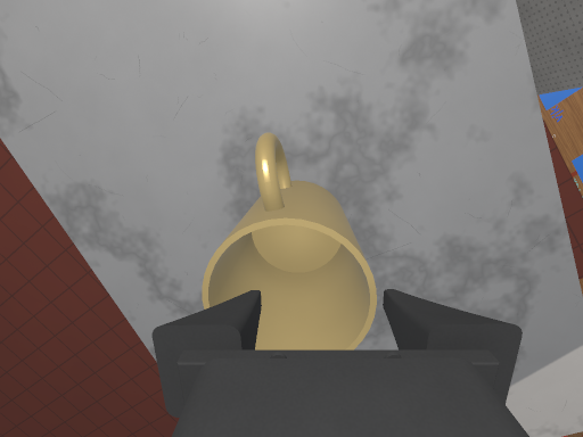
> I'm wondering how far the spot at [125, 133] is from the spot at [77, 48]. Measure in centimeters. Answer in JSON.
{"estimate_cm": 6.5}
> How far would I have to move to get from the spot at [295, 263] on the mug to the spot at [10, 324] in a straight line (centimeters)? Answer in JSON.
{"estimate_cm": 29.2}
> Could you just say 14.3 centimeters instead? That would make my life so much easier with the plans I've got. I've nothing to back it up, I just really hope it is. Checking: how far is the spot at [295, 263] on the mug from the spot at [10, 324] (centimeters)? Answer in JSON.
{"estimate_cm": 29.2}
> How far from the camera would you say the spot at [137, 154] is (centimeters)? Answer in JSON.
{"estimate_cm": 22.3}
